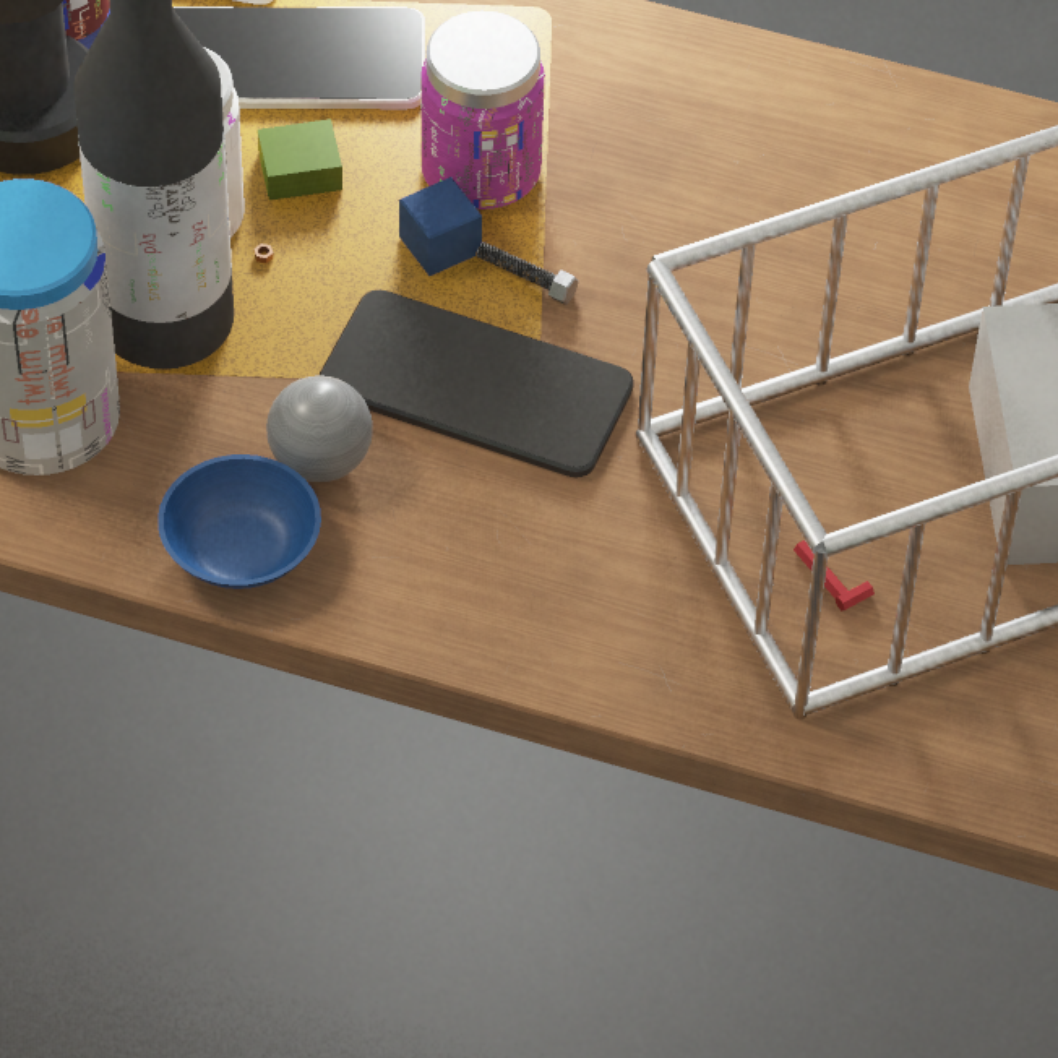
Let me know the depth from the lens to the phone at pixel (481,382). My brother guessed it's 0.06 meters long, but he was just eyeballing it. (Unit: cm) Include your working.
Physical span ≈ 16.1 cm
Edge pixels: (339, 337), (614, 428)
Span in pixels = √((614 − 339)² + (428 − 337)²) = 290 px
Focal length ≈ 4060 px
Distance = focal length × physical span ÷ span in pixels = 4060 × 16.1 ÷ 290 = 225.4 cm
